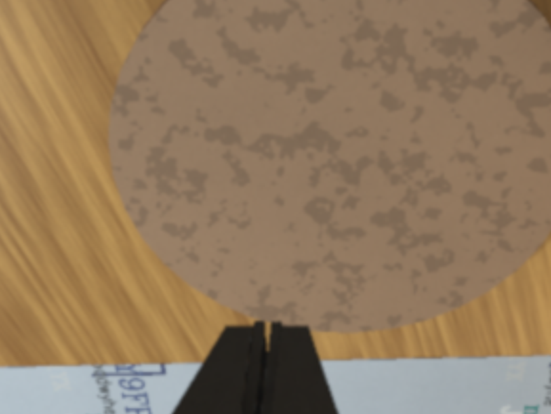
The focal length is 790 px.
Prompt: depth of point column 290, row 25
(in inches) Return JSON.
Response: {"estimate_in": 5}

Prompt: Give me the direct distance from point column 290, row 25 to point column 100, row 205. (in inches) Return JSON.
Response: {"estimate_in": 2}

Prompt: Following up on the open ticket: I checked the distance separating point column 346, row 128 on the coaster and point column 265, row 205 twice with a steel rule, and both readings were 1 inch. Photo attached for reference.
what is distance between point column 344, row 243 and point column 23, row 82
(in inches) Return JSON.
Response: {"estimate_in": 3}

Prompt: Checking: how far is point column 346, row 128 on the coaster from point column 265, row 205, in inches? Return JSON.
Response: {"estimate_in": 1}

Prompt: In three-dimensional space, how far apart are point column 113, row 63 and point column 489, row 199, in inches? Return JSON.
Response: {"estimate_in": 3}

